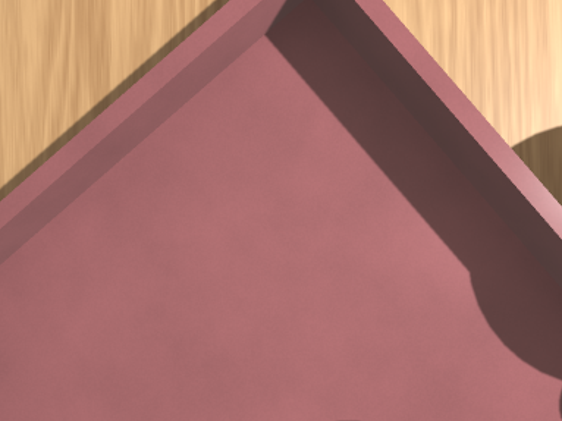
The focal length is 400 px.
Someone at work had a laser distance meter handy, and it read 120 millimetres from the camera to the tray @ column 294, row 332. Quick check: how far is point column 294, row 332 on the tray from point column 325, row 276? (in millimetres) 20
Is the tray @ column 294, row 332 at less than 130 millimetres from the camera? yes
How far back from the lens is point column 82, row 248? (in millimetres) 122
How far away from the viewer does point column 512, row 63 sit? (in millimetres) 134
